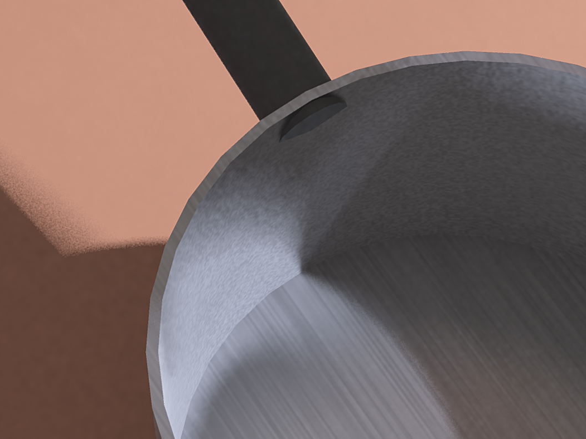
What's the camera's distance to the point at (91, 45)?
69.2 cm.

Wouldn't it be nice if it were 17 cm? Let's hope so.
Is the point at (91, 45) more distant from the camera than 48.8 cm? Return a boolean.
True

